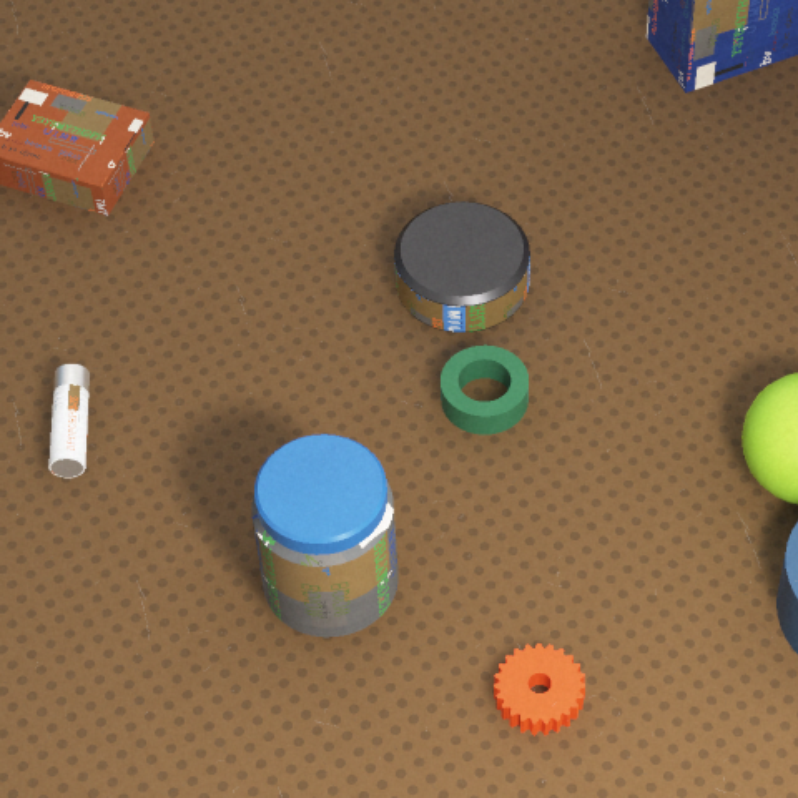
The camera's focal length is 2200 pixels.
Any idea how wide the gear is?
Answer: 0.05 m.
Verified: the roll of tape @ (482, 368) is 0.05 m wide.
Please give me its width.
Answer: 0.05 m.
